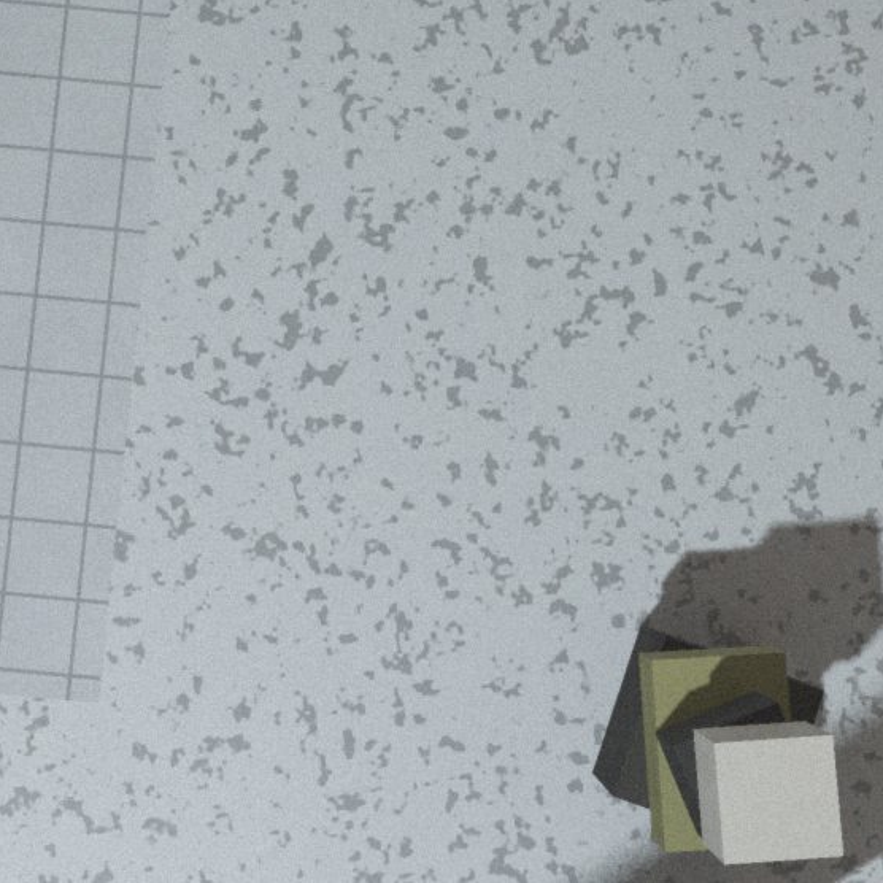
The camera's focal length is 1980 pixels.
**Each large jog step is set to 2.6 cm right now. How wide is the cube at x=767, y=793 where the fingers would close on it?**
The span of the cube at x=767, y=793 from edge to edge is 3.9 cm.

